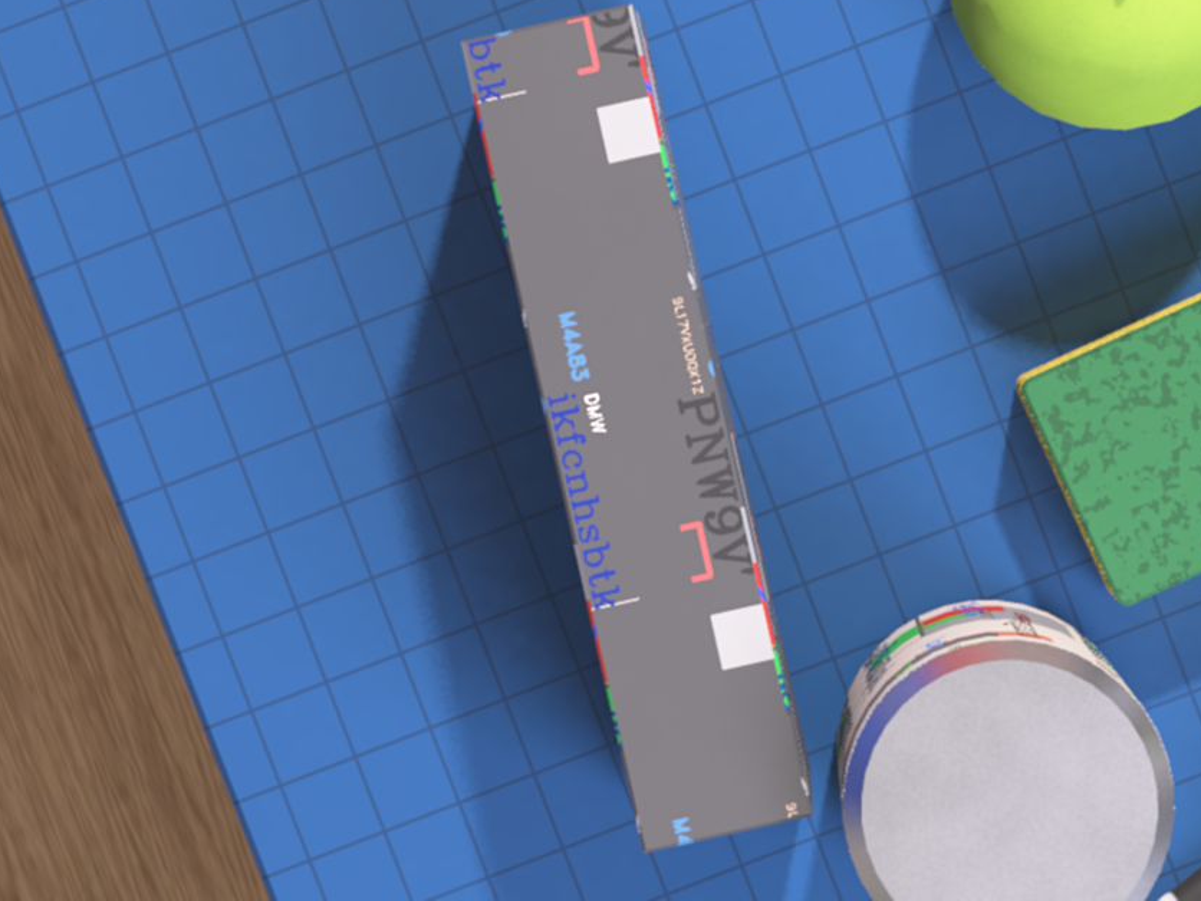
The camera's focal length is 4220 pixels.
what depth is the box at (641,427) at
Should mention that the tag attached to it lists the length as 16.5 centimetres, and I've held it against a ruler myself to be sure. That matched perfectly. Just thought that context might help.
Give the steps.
True size = 16.5 cm (your figure)
Opposite edges: (550, 21), (731, 832)
Size in pixels = √((731 − 550)² + (832 − 21)²) = 831 px
Depth = focal length × true size ÷ size in pixels = 4220 × 16.5 ÷ 831 = 83.8 cm
